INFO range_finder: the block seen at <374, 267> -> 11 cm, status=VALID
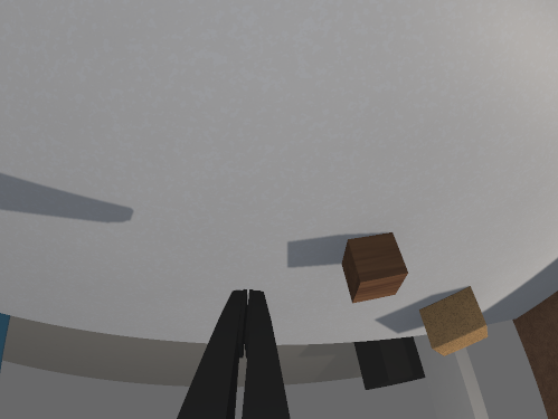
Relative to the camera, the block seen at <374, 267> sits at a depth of 11 cm.
